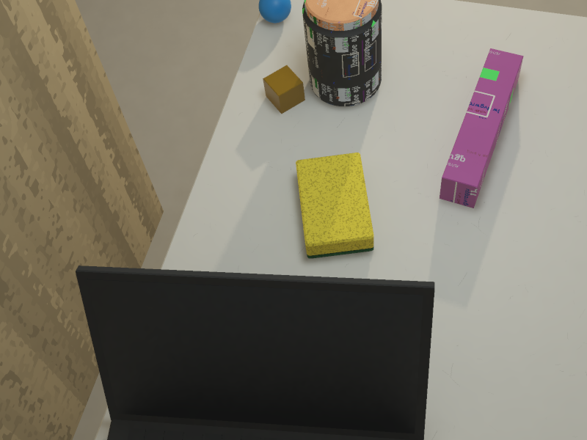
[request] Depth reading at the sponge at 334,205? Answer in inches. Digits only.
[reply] 36
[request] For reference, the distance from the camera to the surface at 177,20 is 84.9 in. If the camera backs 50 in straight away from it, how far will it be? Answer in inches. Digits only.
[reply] 134.9
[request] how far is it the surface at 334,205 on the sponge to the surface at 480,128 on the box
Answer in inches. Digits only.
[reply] 7.3
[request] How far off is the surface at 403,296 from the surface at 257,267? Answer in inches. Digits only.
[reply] 10.1
